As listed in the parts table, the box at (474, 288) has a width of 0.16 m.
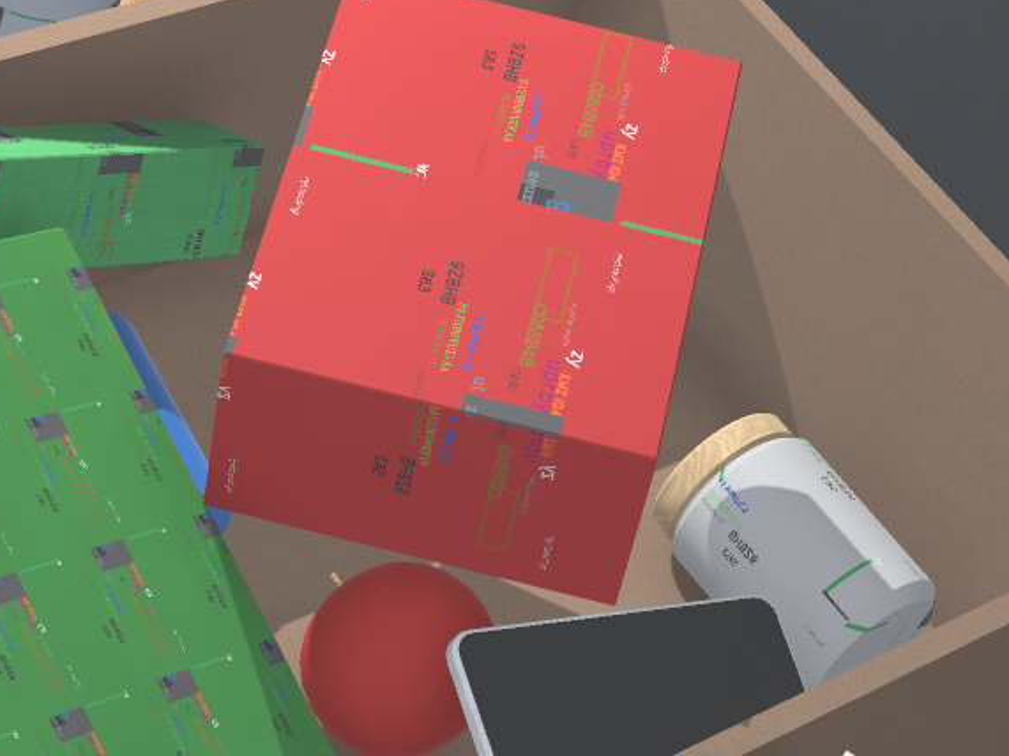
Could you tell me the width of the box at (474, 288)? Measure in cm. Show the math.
Actual size = 16.0 cm (given)
There's nothing to calculate: the width is 16.0 cm.
